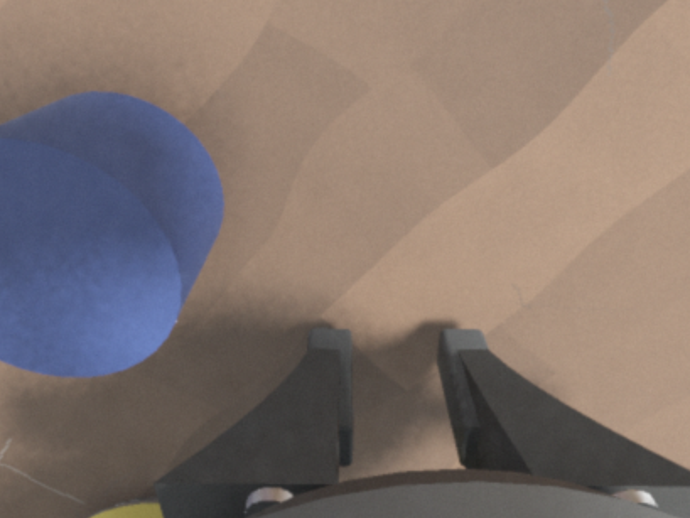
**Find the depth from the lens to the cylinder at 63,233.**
65 millimetres

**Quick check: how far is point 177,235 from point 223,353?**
49 millimetres

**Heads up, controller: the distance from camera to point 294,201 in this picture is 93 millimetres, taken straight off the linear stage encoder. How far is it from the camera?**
93 millimetres

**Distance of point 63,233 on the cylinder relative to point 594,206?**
89 millimetres

